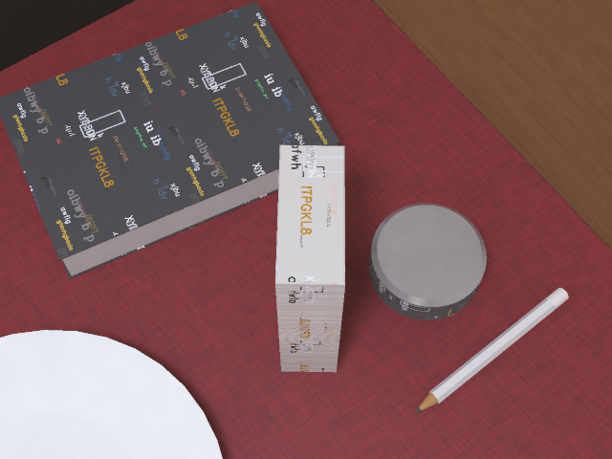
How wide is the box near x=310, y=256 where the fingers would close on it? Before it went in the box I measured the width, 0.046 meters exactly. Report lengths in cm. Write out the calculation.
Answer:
Physical size ≈ 4.6 cm (as stated)
Answer: 4.6 cm
